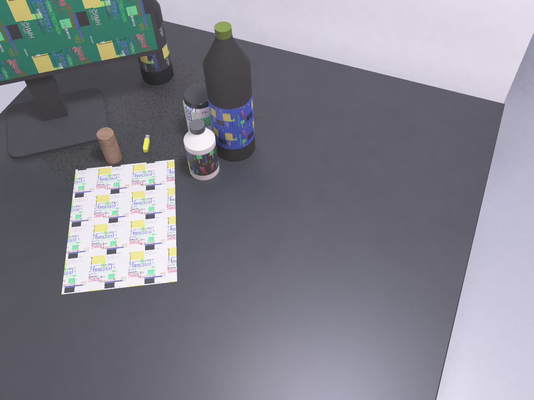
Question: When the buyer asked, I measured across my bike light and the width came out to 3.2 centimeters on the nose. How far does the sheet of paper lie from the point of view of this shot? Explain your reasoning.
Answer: True size: about 21.0 cm
Endpoints: (69, 228), (175, 225)
Apparent size = sqrt((175 - 69)^2 + (228 - 225)^2) = 106 px
Focal length: about 570 px
Distance = focal length * true size / apparent size = 570 * 21.0 / 106 = 112.9 cm
